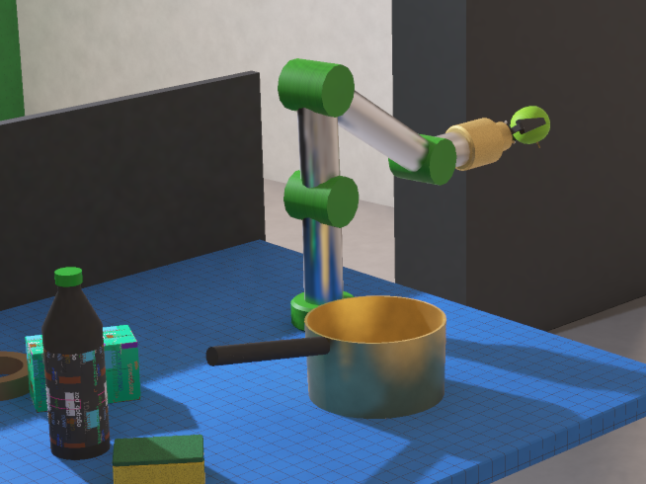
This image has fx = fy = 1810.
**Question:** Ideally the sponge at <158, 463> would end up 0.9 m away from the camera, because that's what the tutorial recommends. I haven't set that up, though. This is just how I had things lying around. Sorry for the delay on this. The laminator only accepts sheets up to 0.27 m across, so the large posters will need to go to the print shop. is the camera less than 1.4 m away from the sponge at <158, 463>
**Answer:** No.

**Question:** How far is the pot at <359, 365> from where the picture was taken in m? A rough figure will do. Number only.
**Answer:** 2.1

